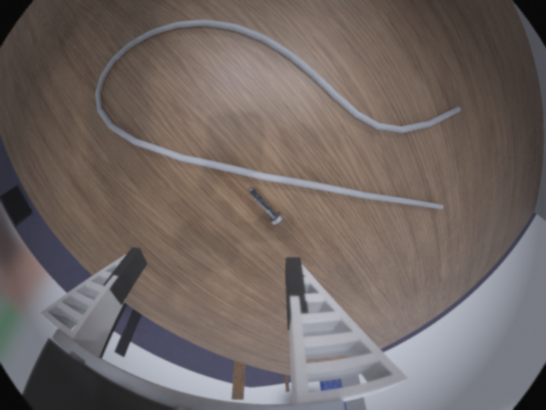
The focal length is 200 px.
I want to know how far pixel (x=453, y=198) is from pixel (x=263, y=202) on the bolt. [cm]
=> 21.9 cm
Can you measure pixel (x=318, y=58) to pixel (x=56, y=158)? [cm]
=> 29.8 cm
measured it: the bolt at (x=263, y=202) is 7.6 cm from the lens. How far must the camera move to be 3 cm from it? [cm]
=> 4.6 cm
